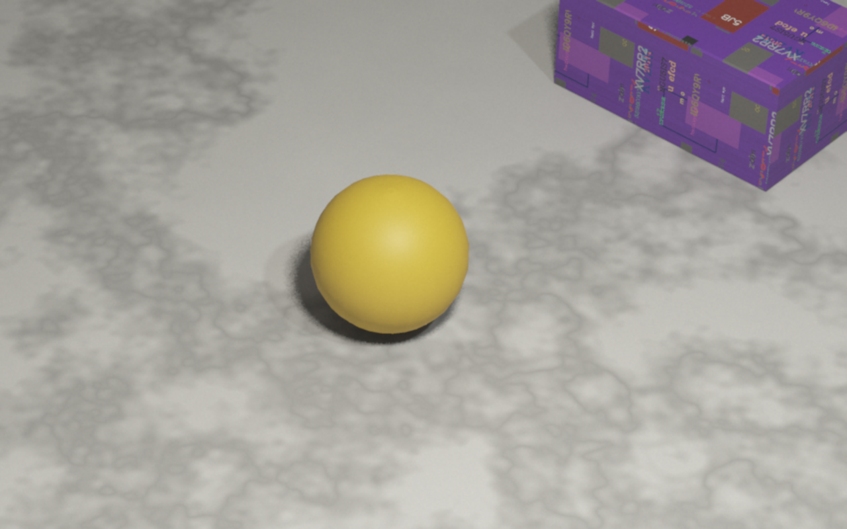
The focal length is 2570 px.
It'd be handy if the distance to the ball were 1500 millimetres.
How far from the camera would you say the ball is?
Approx. 1045 millimetres
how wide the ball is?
Approx. 66 millimetres
